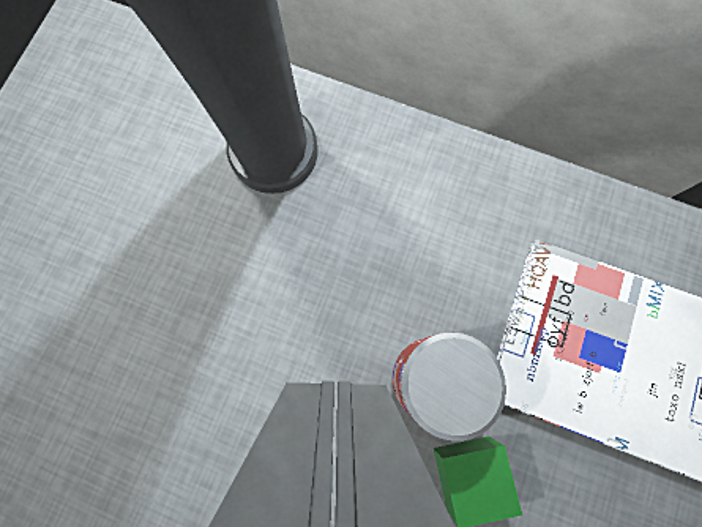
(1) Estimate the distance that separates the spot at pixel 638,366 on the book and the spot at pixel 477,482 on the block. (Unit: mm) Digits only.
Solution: 181
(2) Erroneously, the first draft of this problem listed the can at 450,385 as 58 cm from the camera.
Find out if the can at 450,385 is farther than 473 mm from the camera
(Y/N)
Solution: N
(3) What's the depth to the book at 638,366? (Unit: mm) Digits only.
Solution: 472
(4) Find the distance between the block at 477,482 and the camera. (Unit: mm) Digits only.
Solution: 423
